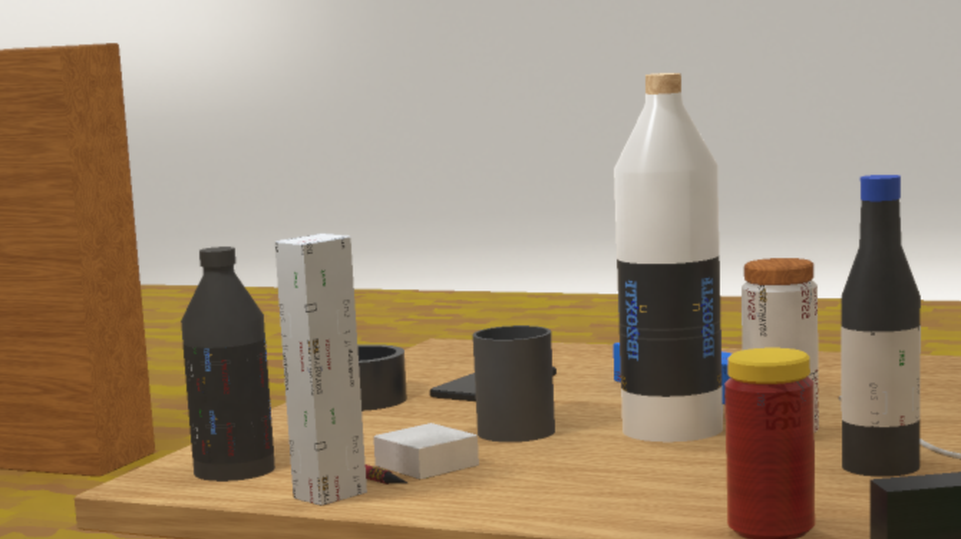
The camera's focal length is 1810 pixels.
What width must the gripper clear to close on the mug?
0.07 m.
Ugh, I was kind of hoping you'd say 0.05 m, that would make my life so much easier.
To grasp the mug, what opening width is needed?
0.07 m.
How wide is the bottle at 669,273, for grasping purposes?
0.09 m.
